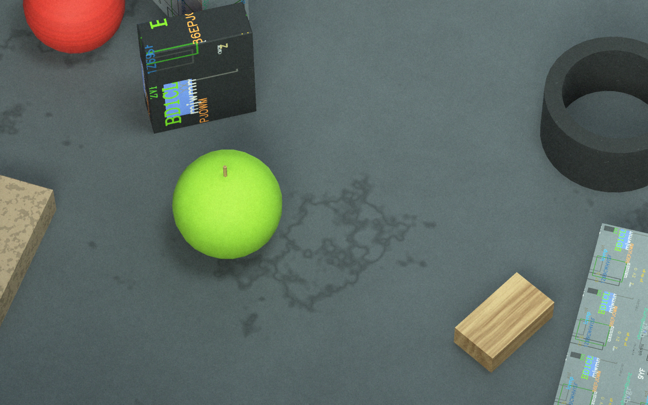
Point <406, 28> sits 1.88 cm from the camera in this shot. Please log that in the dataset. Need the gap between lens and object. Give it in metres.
Roughly 1.88 metres. The 1.88 cm figure must have the wrong number or unit.
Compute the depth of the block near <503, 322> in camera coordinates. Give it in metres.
1.72 metres
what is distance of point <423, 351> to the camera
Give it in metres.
1.73 metres
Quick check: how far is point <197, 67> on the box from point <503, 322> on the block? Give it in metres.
0.28 metres
